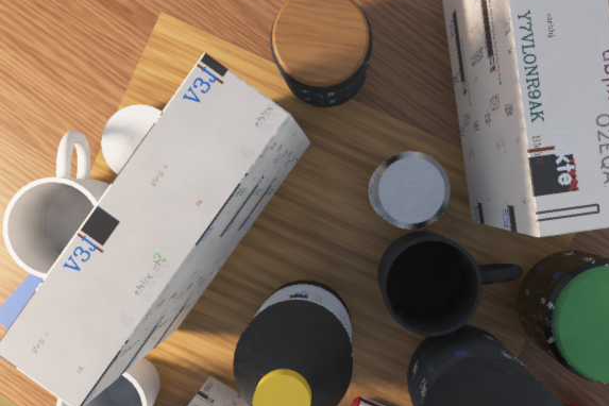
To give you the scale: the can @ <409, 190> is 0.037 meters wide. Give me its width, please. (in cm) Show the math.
Physical size = 3.7 cm (as stated)
So the width is 3.7 cm.
